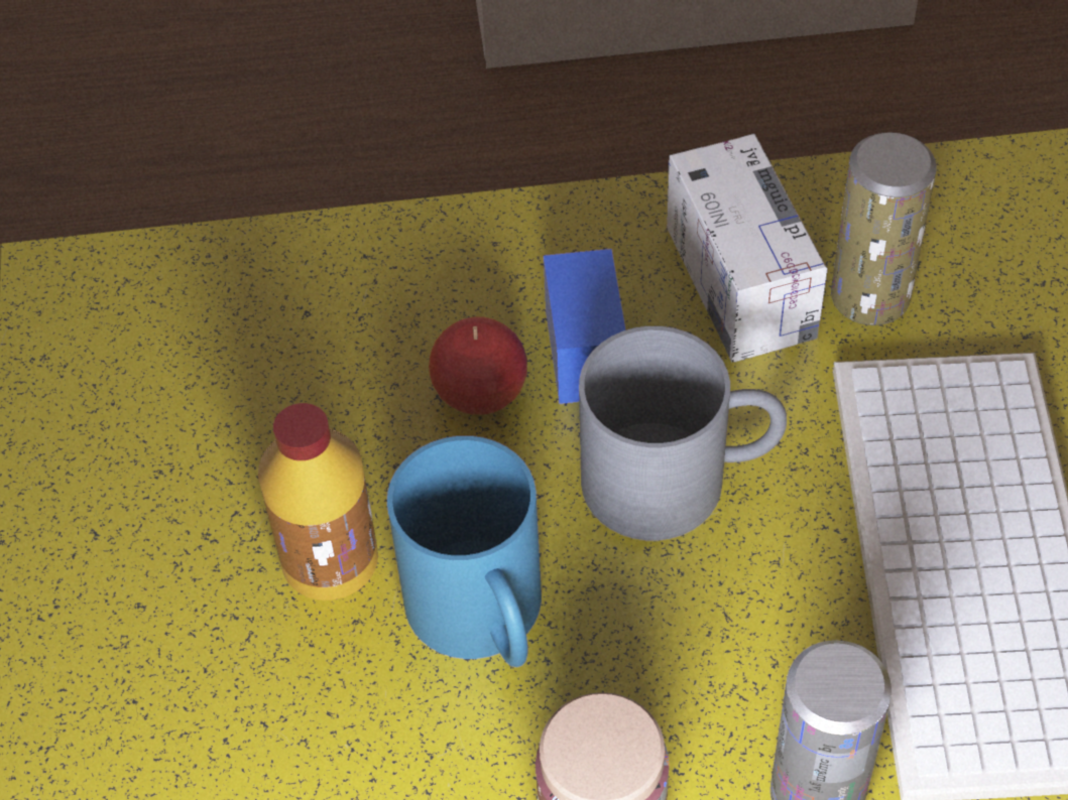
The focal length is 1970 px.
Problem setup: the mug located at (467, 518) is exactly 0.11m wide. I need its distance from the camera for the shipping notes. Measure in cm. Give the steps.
True size: about 11.0 cm, as given
Edges: (395, 556), (539, 548)
Size in the image = sqrt((539 - 395)^2 + (556 - 548)^2) = 144 px
Distance from the camera = focal length * true size / size in the image = 1970 * 11.0 / 144 = 150.5 cm
